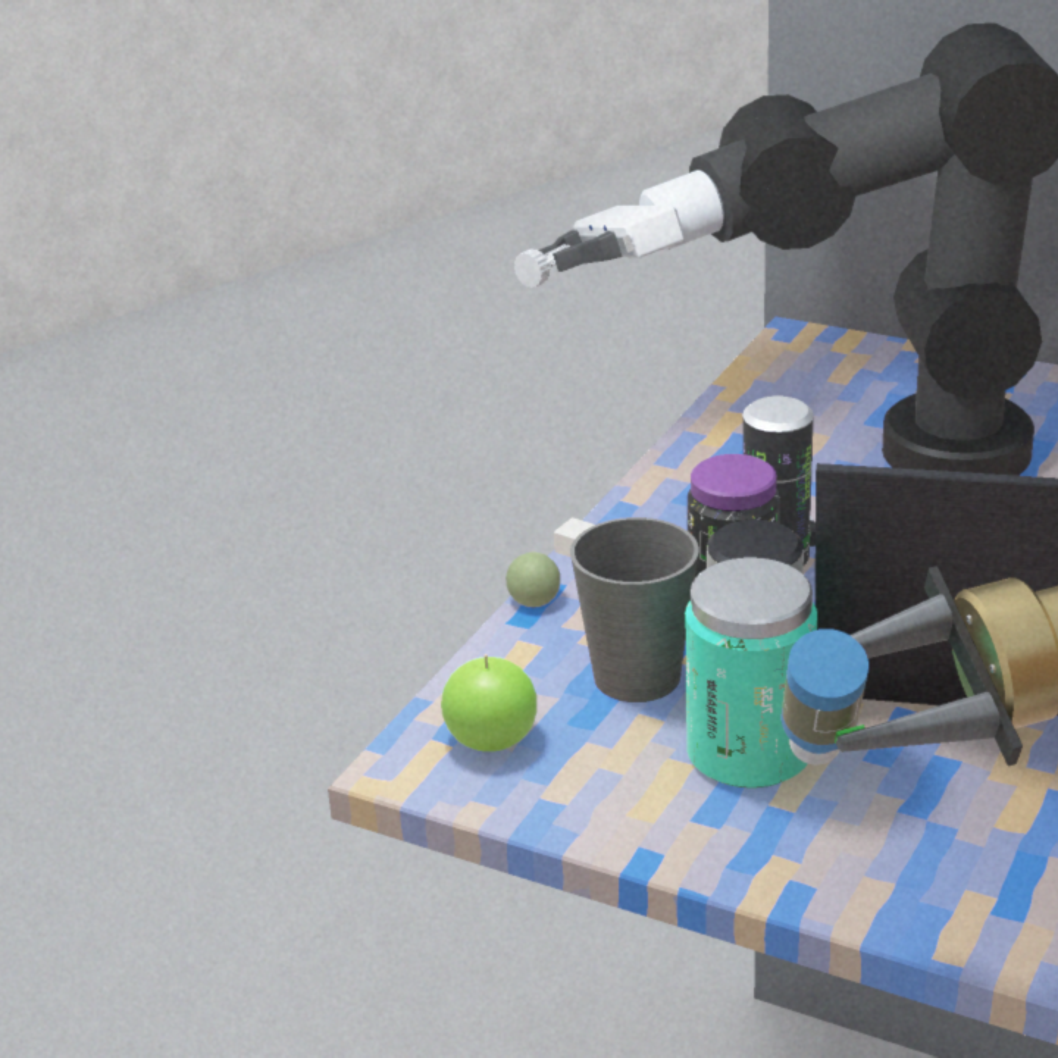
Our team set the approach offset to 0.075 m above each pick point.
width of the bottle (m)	0.041
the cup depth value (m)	1.375
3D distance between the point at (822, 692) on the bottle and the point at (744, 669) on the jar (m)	0.189
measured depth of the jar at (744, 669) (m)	1.282
